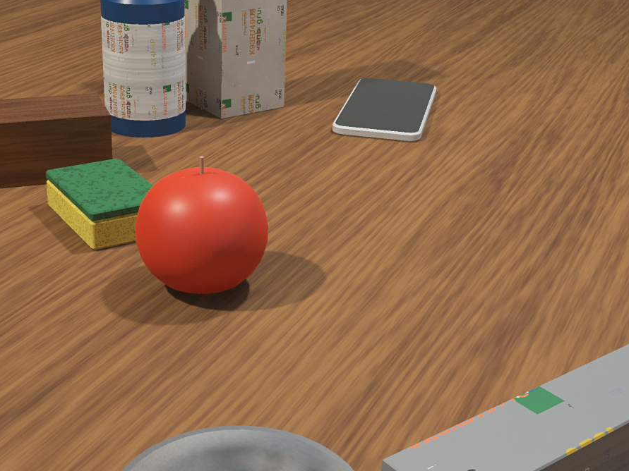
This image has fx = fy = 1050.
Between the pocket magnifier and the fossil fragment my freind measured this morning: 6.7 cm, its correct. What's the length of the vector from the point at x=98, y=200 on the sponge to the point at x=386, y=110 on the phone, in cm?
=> 34.2
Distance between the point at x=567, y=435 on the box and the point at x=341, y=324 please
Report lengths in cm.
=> 18.1
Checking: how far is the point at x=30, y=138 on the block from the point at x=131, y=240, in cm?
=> 13.2
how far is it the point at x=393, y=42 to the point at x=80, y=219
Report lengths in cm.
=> 61
